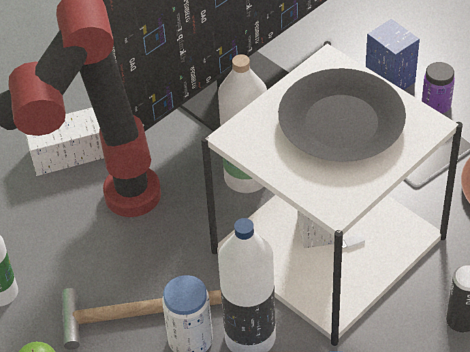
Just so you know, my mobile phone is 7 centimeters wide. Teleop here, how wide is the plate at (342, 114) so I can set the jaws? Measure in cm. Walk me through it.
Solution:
Depth ≈ 197.6 cm
Opposite edges: (278, 115), (405, 115)
Apparent span = 405 - 278 = 127 px
Focal length ≈ 1200 px
Real span = depth · apparent span / focal length = 197.6 · 127 / 1200 = 20.9 cm
